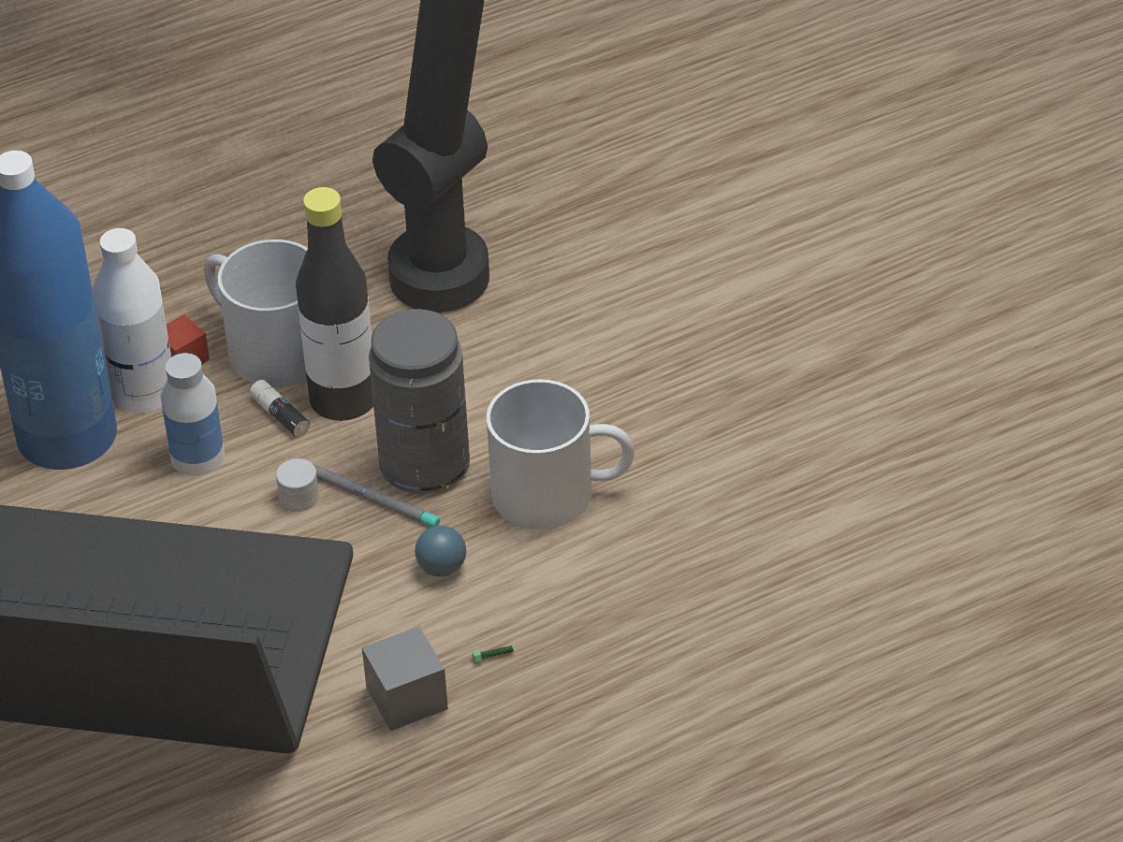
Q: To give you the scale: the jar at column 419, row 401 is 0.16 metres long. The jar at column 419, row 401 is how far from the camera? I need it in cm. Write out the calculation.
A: True size = 16.0 cm (from the question)
Edge pixels: (411, 310), (429, 493)
Size in pixels = sqrt((429 - 411)^2 + (493 - 310)^2) = 184 px
Focal length ≈ 3220 px
Depth = focal length * true size / size in pixels = 3220 * 16.0 / 184 = 280.0 cm
